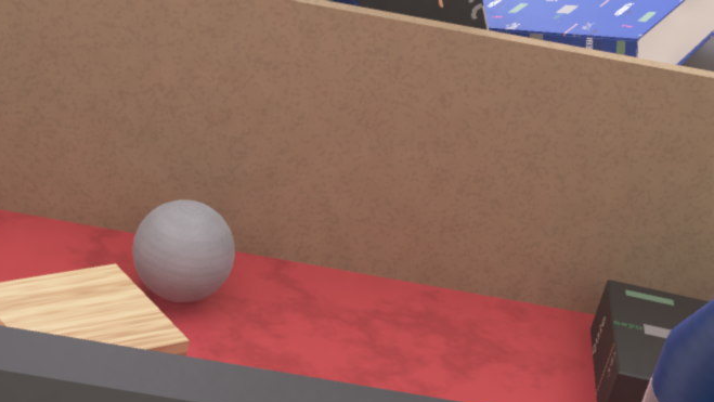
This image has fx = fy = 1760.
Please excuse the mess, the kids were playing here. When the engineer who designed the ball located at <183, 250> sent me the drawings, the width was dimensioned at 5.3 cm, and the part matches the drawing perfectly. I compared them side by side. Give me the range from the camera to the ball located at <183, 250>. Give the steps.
True size ~ 5.3 cm (from the question)
Opposite edges: (139, 229), (229, 274)
Size in pixels = sqrt((229 - 139)**2 + (274 - 229)**2) = 101 px
Depth = focal length * true size / size in pixels = 1760 * 5.3 / 101 = 92.4 cm
